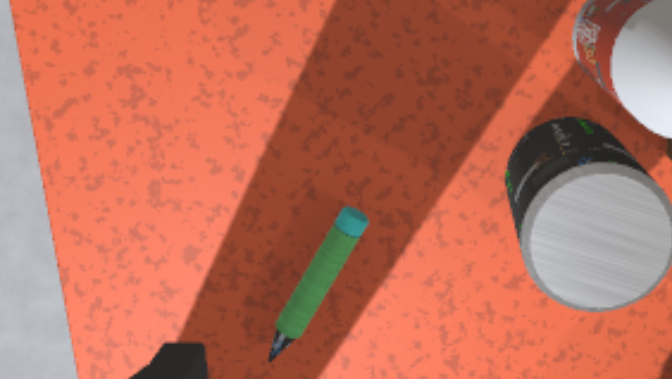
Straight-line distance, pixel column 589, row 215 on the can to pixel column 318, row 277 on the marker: 0.183 m.
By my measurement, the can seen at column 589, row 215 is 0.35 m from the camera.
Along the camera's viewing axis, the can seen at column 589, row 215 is 0.35 m out.
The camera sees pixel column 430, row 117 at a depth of 0.458 m.
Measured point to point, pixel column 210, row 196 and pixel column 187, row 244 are 0.034 m apart.
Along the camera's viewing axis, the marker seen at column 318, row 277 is 0.478 m out.
